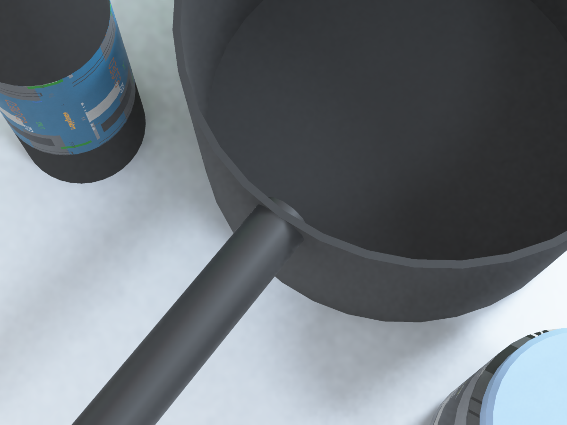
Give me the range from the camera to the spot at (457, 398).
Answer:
The spot at (457, 398) is at a depth of 40.8 cm.
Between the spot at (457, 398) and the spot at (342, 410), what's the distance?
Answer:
A string stretched from the spot at (457, 398) to the spot at (342, 410) would measure 8.4 cm.
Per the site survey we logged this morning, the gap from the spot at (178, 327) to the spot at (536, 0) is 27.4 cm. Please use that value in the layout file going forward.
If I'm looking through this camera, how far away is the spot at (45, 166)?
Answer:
The spot at (45, 166) has a depth from the camera of 49.7 cm.
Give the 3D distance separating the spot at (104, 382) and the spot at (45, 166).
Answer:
In the real scene, the spot at (104, 382) and the spot at (45, 166) are separated by 10.3 cm, point to point.
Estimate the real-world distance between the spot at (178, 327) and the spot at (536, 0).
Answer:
Straight-line distance, the spot at (178, 327) to the spot at (536, 0): 27.4 cm.
